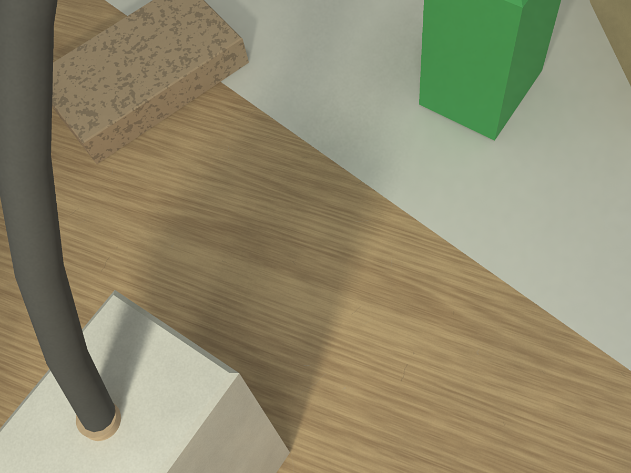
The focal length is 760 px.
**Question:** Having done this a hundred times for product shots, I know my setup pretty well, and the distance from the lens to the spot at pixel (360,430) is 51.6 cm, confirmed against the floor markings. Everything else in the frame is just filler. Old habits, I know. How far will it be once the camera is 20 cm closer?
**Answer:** 31.6 cm.

